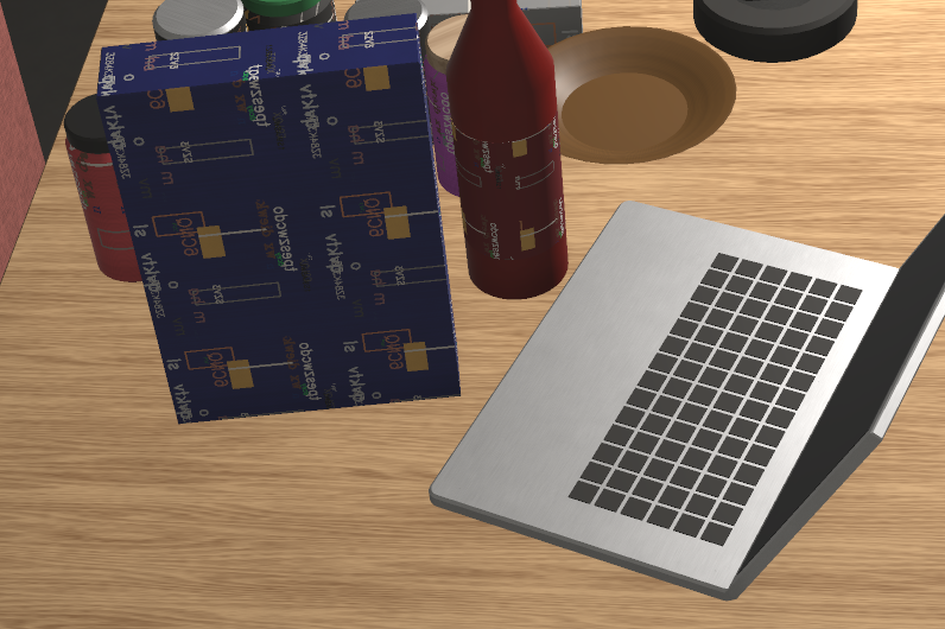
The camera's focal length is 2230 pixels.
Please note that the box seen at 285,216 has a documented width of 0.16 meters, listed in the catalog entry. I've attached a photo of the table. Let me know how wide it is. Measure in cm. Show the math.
Actual size = 16.0 cm (from the question)
There's nothing to calculate: the width is 16.0 cm.
